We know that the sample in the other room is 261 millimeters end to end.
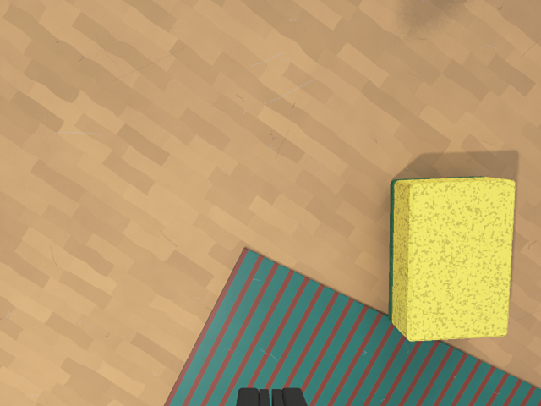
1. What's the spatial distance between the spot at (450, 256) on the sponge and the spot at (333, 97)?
A string stretched from the spot at (450, 256) on the sponge to the spot at (333, 97) would measure 126 millimeters.
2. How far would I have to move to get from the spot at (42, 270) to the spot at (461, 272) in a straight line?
Measured in 3D, the distance from the spot at (42, 270) to the spot at (461, 272) is 274 millimeters.
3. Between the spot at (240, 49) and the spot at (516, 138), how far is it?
From the spot at (516, 138) to the spot at (240, 49) it is 198 millimeters.
